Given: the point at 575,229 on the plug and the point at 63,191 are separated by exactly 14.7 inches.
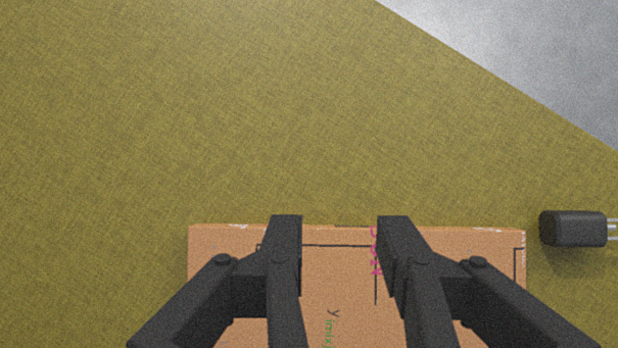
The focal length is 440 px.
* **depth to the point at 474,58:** 43.7 inches.
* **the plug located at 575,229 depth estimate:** 11.8 inches.
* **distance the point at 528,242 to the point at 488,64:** 35.1 inches.
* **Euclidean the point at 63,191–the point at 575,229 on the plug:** 14.7 inches.
